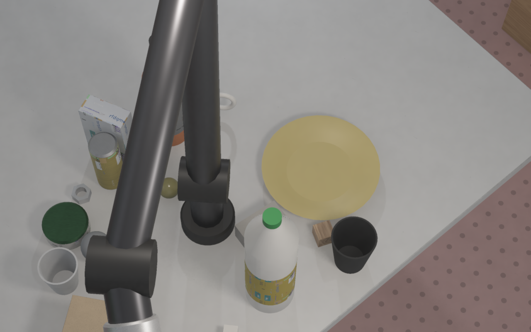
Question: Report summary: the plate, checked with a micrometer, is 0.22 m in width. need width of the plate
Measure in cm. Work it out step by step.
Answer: Physical size = 22.0 cm (given)
There's nothing to calculate: the width is 22.0 cm.
